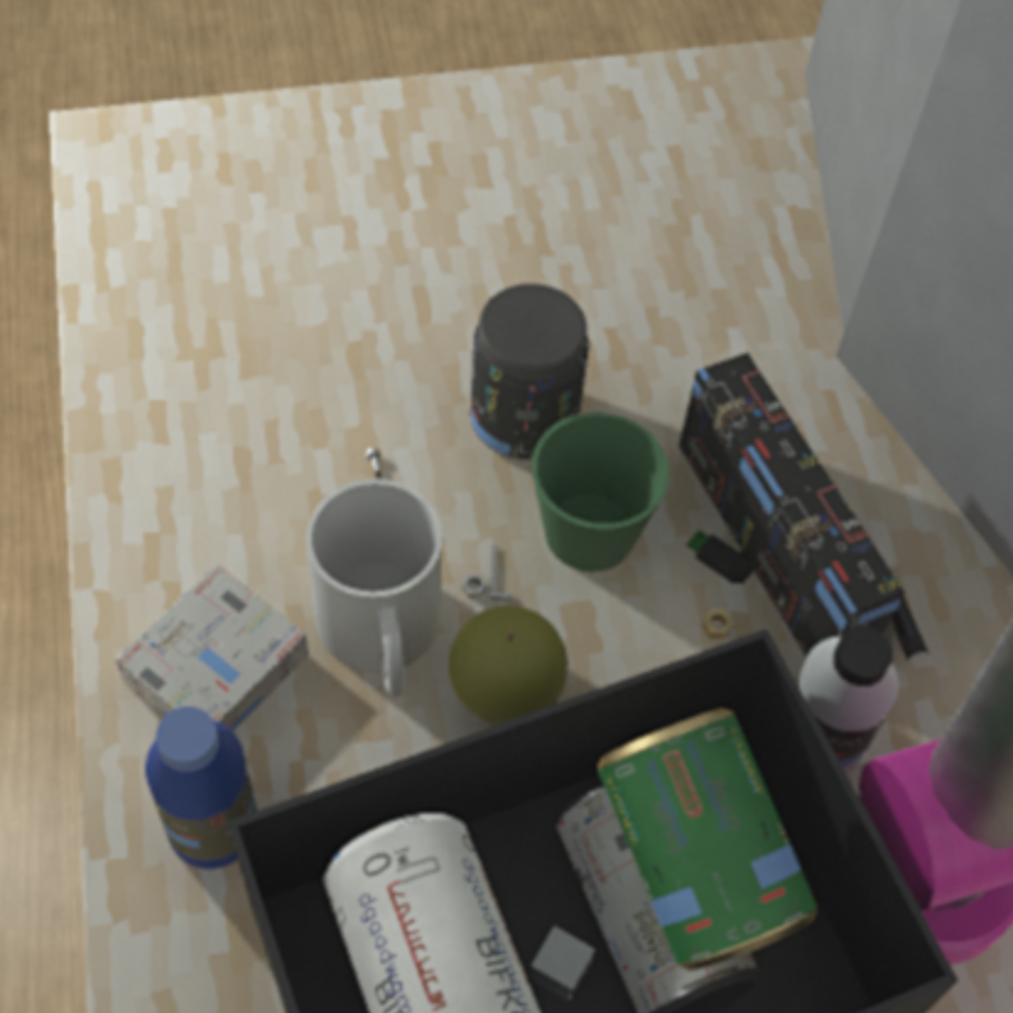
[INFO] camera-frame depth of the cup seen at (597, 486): 41.4 inches
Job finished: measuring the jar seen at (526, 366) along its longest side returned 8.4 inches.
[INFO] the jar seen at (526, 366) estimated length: 8.4 inches
